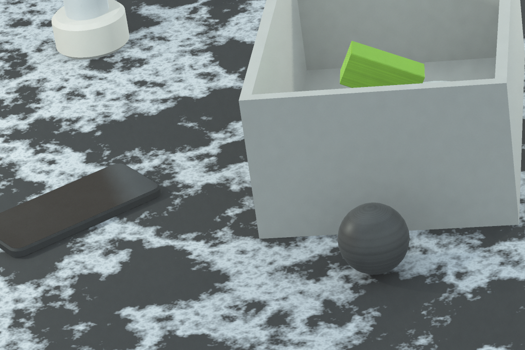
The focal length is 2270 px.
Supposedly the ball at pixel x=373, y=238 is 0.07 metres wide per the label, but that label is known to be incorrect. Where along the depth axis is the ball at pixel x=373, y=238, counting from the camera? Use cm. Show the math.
True span ≈ 5.2 cm
Edges: (338, 233), (408, 243)
Apparent span = sqrt((408 - 338)^2 + (243 - 233)^2) = 71 px
Distance from the camera = focal length * true span / apparent span = 2270 * 5.2 / 71 = 166.3 cm
